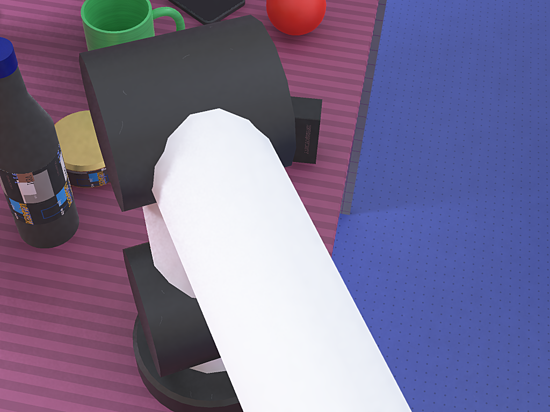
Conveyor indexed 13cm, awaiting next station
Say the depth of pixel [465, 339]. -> 166.6cm
